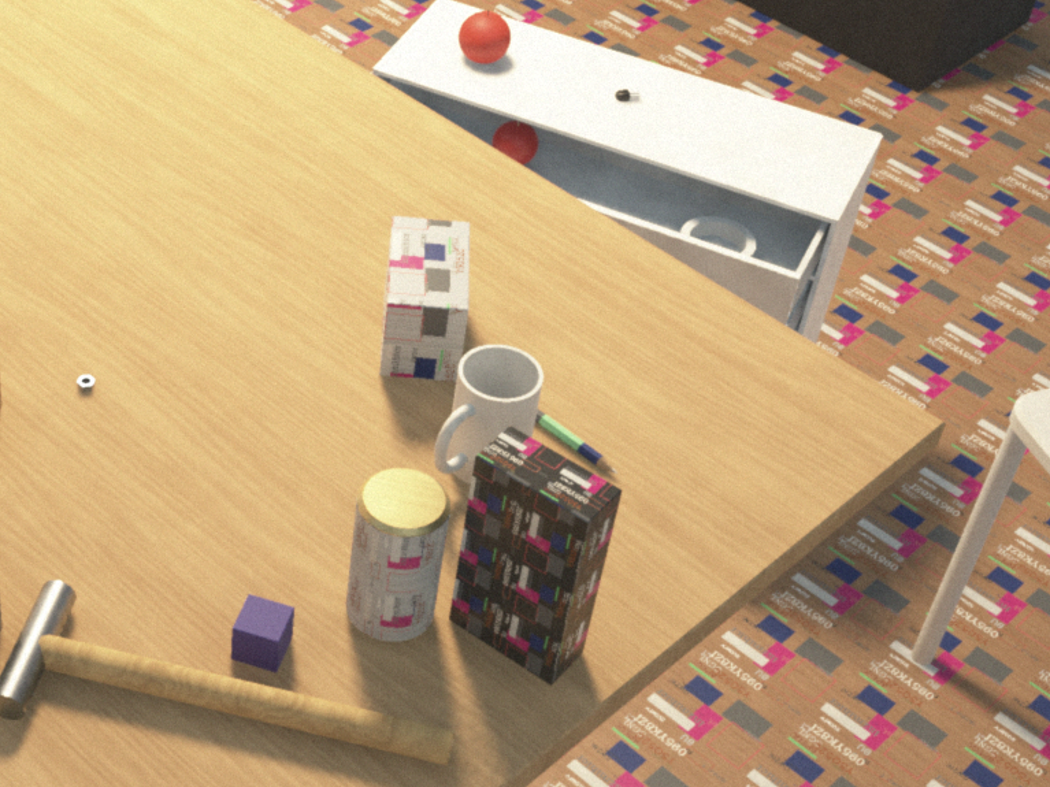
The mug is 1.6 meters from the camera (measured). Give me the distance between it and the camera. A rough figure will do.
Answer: 1.6 meters
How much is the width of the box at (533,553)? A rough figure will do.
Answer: 0.1 meters
